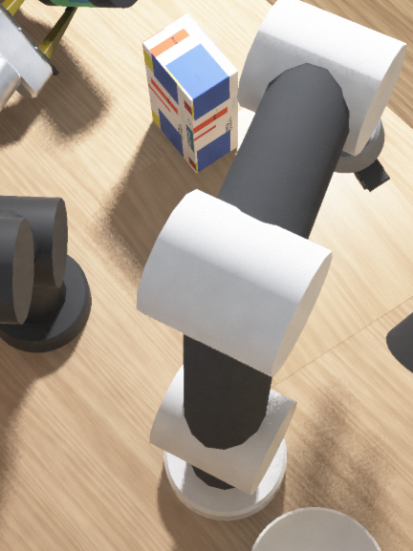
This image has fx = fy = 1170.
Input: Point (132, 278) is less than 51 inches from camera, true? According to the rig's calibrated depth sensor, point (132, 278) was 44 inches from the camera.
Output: Yep.
